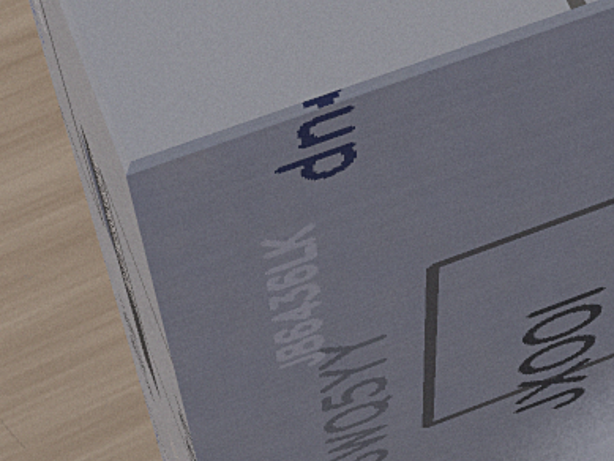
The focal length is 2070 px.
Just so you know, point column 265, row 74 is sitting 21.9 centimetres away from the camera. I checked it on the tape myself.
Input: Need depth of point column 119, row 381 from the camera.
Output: 50.4 centimetres
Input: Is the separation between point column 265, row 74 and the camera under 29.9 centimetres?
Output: yes
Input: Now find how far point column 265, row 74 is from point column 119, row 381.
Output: 29.2 centimetres
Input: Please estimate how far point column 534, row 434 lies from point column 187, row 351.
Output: 9.5 centimetres
